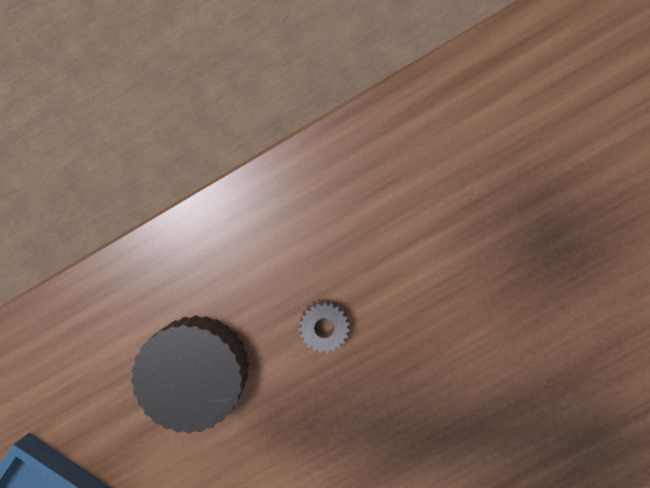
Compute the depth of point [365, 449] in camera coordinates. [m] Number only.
0.248
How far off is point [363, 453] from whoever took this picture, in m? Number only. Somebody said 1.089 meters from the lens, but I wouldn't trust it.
0.248
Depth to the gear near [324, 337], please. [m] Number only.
0.233
